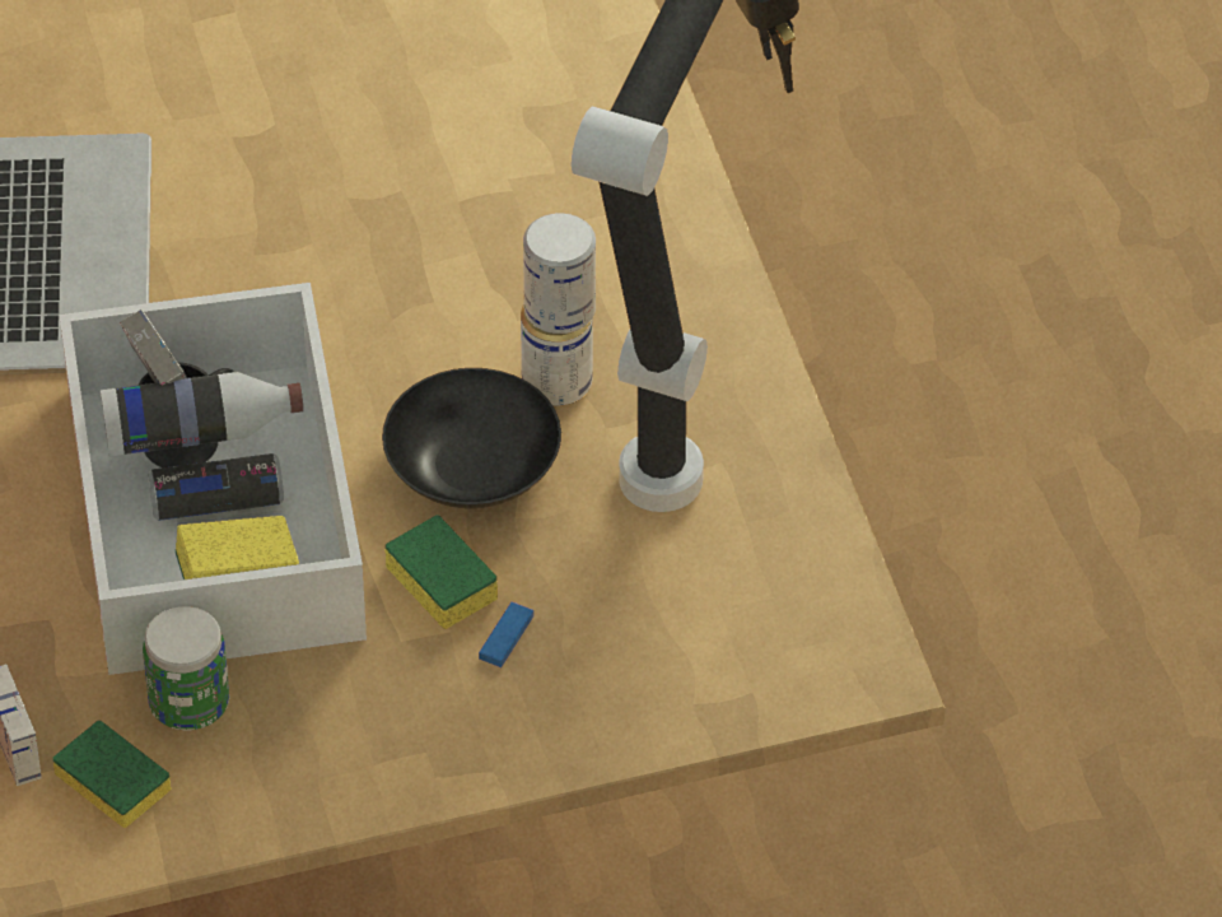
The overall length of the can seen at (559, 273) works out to 0.12 metres.
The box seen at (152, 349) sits 5.2 metres from the camera.
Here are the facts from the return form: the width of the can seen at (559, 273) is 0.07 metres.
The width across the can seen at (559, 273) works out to 0.07 metres.
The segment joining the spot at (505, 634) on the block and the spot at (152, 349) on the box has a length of 0.45 metres.
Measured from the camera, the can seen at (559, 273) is 5.02 metres away.
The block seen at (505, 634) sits 4.97 metres from the camera.
